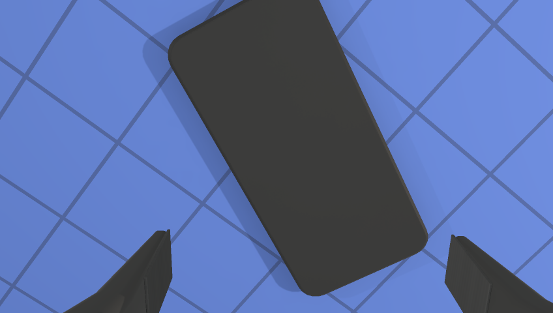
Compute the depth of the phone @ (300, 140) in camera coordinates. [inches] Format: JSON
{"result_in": 9.1}
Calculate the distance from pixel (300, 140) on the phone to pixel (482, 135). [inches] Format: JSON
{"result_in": 3.6}
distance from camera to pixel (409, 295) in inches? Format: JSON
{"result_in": 10.4}
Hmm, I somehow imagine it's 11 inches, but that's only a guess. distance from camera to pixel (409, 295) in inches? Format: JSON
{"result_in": 10.4}
